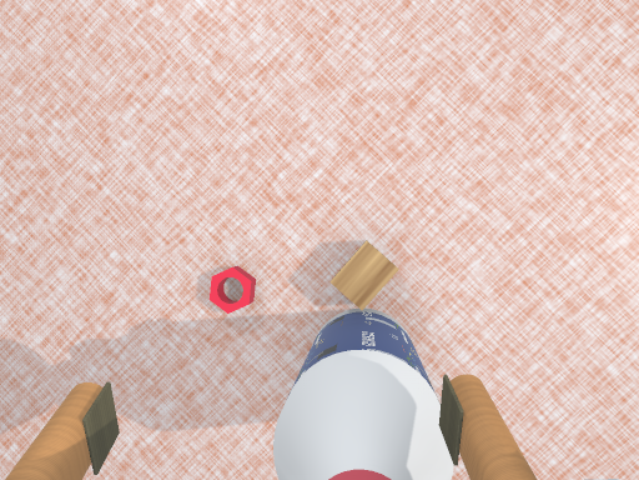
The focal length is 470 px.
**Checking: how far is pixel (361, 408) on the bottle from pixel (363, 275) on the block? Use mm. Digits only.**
122

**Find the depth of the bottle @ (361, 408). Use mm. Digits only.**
156

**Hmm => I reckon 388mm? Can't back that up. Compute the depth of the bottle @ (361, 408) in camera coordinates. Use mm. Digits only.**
156

